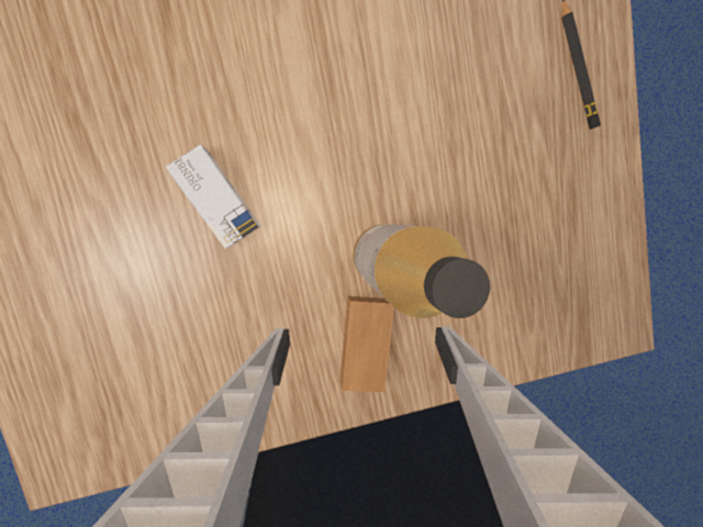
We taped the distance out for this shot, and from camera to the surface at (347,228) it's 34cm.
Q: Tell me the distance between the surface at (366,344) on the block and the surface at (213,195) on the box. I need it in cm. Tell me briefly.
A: Straight line: 18.5cm.
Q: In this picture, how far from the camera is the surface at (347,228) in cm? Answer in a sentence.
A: The depth is 34cm.
